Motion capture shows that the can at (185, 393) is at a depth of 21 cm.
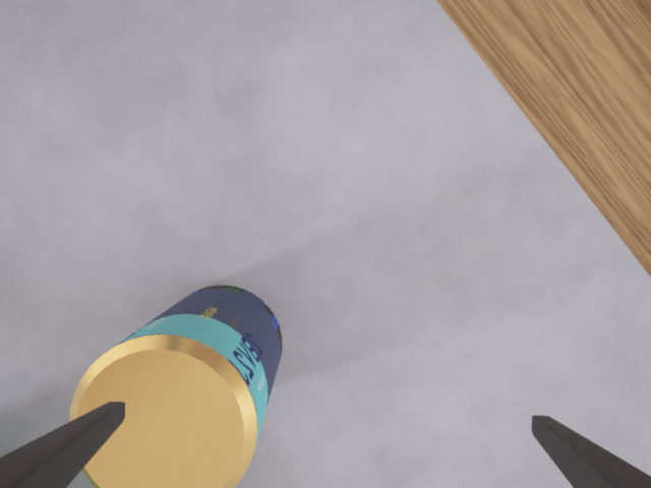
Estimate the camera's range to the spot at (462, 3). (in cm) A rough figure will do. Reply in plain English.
It's 129 cm away.
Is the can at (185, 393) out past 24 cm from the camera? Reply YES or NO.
NO
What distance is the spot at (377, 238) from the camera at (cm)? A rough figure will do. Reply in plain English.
It's 34 cm away.
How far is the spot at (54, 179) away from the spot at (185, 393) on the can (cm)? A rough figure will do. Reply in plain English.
Straight line: 20 cm.
